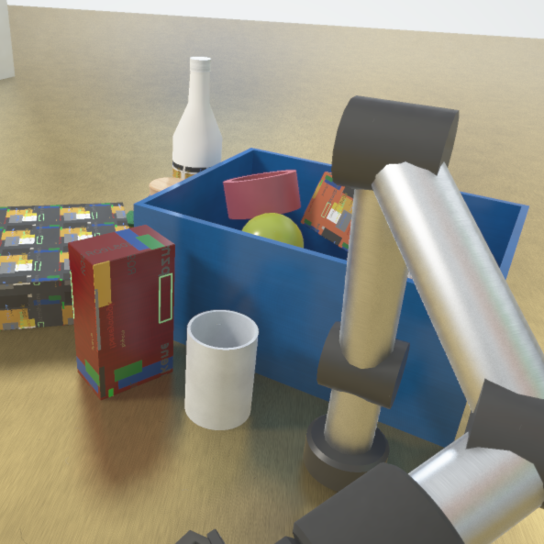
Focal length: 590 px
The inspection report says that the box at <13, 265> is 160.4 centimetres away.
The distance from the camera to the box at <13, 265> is 160.4 centimetres.
